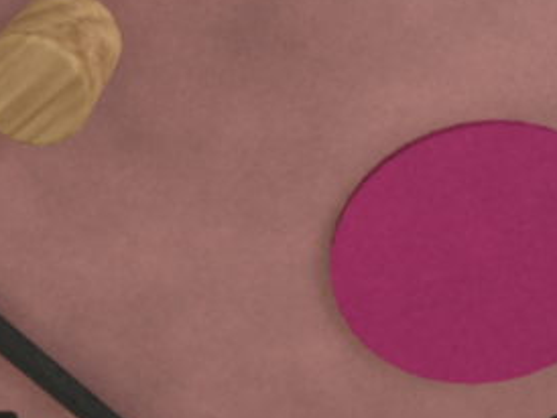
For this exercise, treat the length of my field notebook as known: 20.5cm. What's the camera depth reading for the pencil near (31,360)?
29.7cm
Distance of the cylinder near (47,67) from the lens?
20.9cm
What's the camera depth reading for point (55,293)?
29.4cm
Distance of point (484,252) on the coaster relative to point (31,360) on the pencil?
15.6cm
